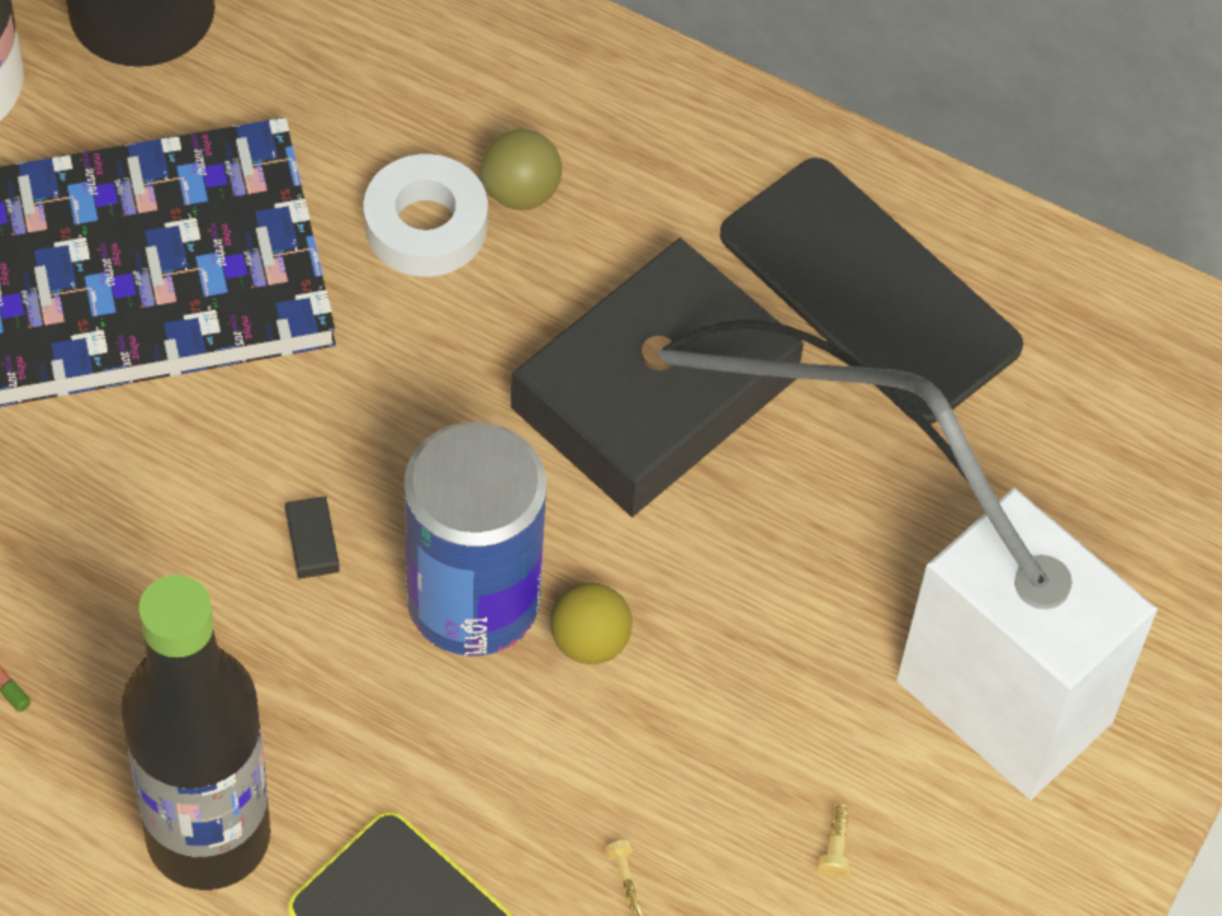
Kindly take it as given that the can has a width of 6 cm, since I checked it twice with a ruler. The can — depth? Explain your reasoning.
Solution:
Real size ≈ 6.0 cm (from the question)
Endpoints: (406, 539), (543, 539)
Apparent size = 543 - 406 = 137 px
Focal length ≈ 3370 px
Depth = focal length * real size / apparent size = 3370 * 6.0 / 137 = 147.6 cm
